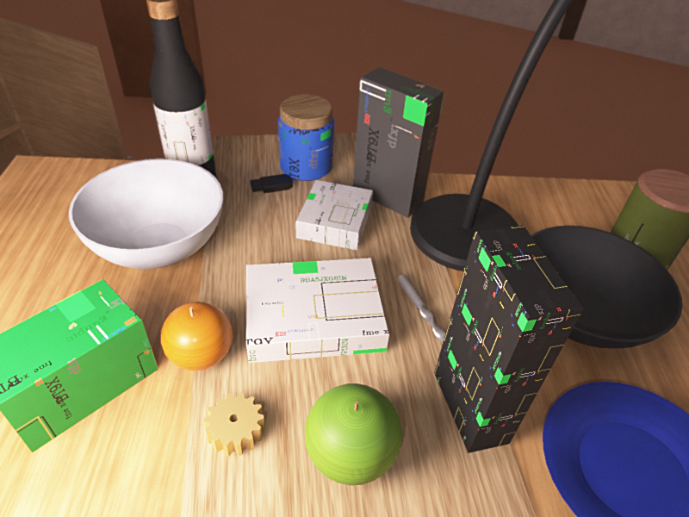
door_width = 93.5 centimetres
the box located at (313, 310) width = 13.3 centimetres
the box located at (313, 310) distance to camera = 53.2 centimetres
